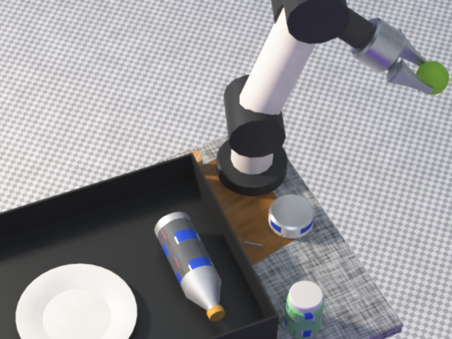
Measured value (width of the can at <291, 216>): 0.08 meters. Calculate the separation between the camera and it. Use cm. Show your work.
True size = 8.0 cm (from the question)
Opposite edges: (269, 216), (313, 216)
Apparent size = 313 - 269 = 44 px
Focal length: about 1280 px
Distance from the camera = focal length * true size / apparent size = 1280 * 8.0 / 44 = 232.7 cm
